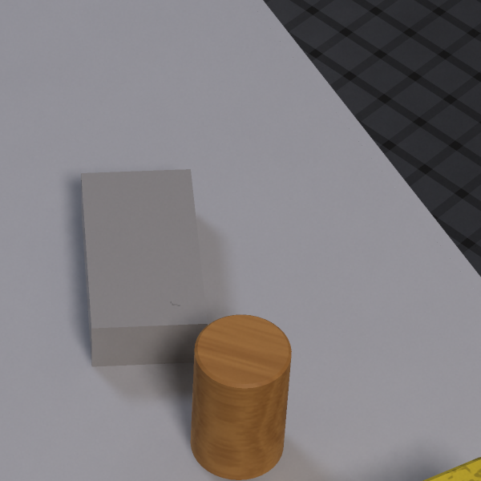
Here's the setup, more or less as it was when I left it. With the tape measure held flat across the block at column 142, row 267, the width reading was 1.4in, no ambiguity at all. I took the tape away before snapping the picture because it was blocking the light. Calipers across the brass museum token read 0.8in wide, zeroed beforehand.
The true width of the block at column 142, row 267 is 1.4in.
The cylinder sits 28.2in from the camera.
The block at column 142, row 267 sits 30.7in from the camera.
